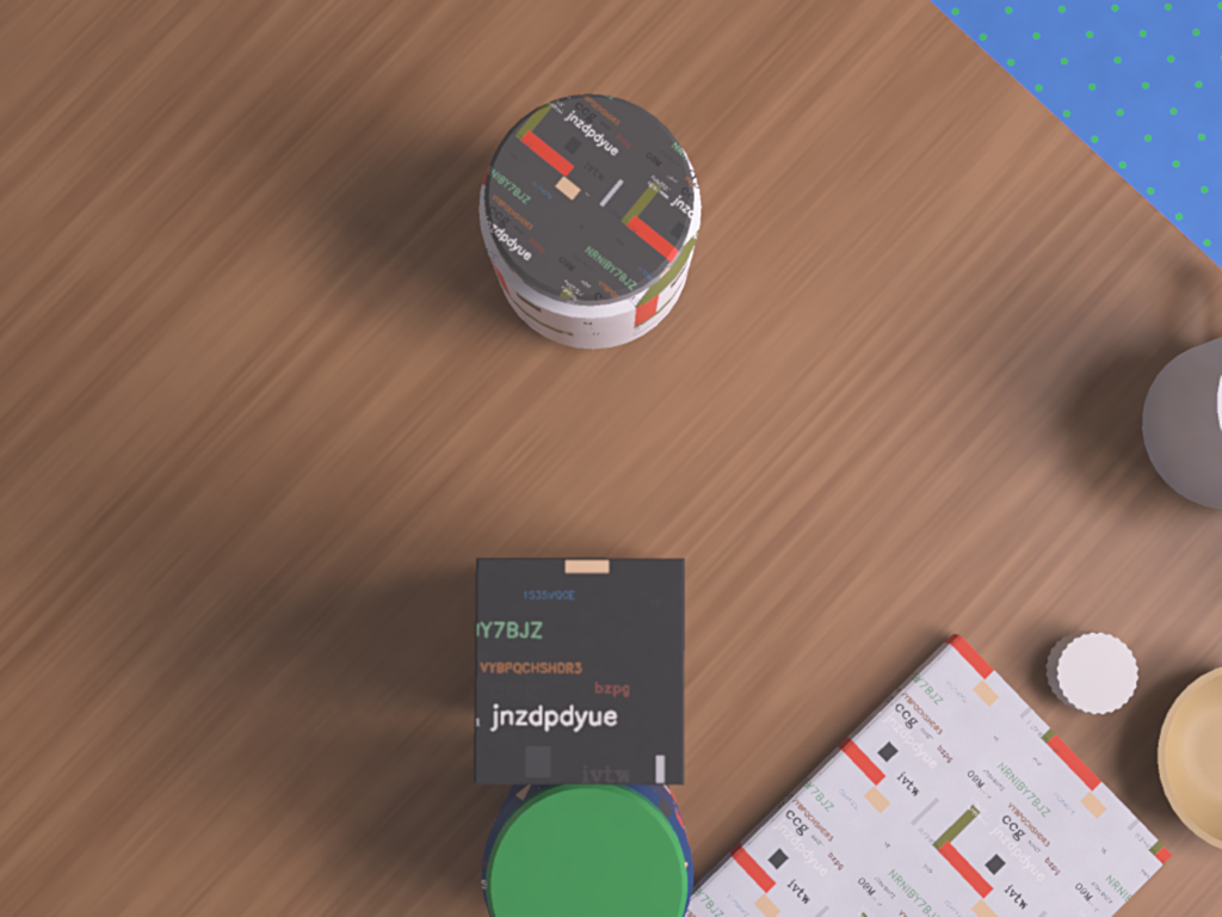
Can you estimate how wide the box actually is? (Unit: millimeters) My estimate is 64 mm.
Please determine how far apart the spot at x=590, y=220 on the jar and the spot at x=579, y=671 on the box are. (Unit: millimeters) They're about 185 mm apart.
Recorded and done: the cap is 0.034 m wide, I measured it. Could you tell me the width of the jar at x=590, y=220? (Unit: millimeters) 78 mm wide.
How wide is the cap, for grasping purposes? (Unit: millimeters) 34 mm wide.
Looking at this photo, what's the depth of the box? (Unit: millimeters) That's 415 mm.
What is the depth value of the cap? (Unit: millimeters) The depth is 580 mm.
